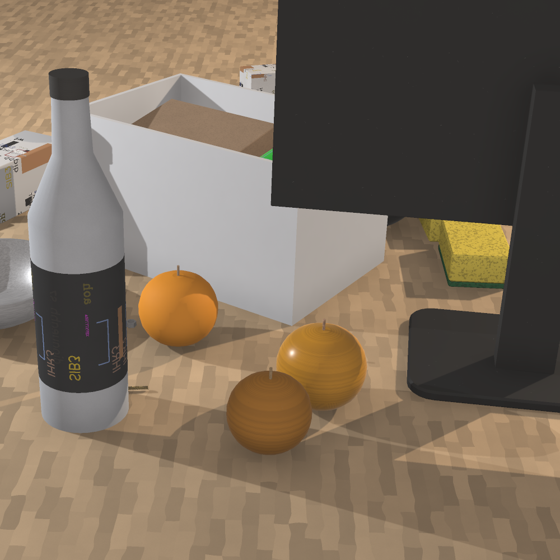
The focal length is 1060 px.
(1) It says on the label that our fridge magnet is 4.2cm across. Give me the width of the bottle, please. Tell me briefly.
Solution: Measured across, the bottle comes to 7.4cm.
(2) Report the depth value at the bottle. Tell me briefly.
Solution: Along the camera's viewing axis, the bottle is 83.8cm out.
